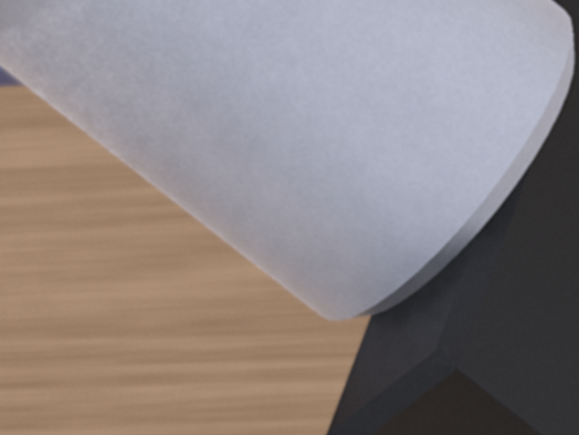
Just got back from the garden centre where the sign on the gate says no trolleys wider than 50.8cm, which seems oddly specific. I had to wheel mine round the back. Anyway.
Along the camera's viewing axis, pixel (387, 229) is 76.5cm out.
